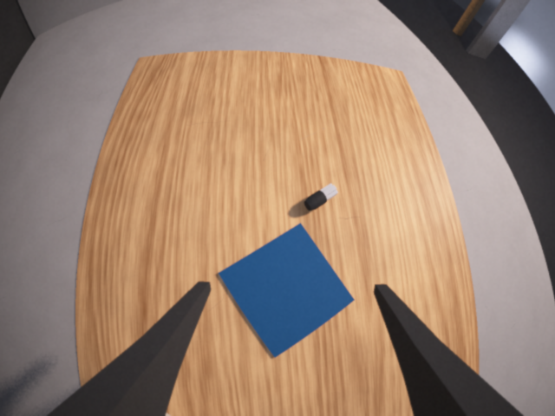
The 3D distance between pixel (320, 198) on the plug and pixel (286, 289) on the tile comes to 8.9 centimeters.
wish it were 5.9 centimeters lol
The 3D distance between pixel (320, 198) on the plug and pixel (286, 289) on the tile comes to 8.9 centimeters.
